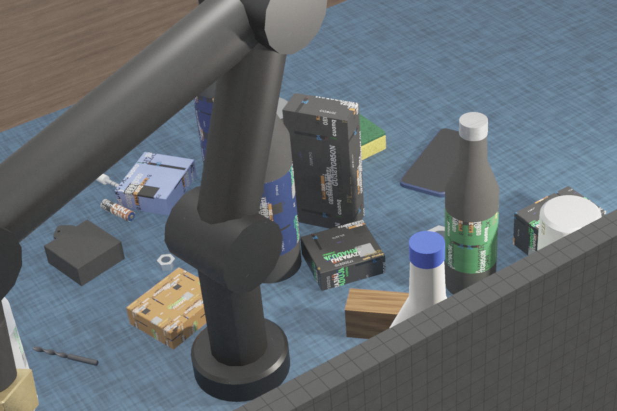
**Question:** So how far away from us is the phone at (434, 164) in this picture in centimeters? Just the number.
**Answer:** 156.8

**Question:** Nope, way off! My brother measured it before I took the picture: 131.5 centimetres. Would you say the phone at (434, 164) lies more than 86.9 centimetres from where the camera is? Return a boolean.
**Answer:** True

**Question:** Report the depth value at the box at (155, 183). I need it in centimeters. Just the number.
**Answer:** 129.4

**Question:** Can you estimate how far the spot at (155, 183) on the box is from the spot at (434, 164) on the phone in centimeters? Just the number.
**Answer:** 31

